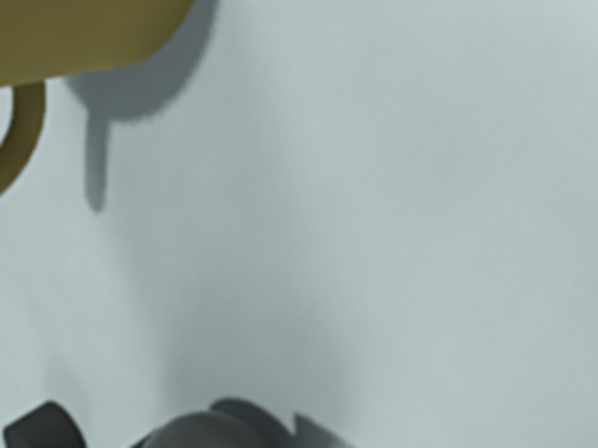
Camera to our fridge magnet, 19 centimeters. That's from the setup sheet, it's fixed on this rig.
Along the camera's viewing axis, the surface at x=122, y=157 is 18 centimeters out.
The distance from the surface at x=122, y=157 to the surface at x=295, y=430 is 9 centimeters.
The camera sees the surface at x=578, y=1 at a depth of 10 centimeters.
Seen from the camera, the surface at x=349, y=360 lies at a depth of 15 centimeters.
